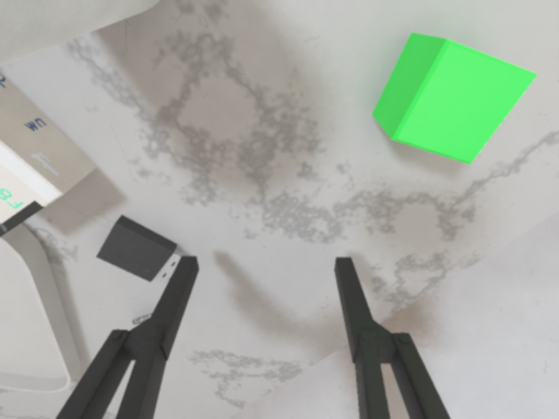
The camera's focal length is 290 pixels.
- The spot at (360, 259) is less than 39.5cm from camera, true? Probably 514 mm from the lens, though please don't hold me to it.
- Yep
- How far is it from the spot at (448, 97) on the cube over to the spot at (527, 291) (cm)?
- About 18.7cm
